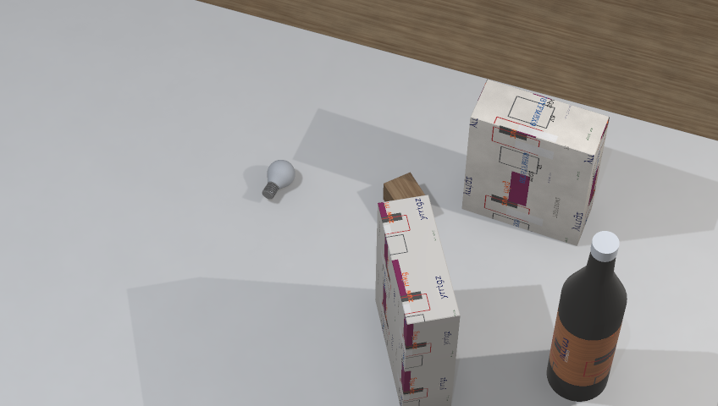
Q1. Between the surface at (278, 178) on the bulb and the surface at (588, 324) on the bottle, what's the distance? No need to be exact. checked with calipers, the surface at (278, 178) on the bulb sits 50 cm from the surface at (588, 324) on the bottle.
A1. I'll go with the given 50 cm.

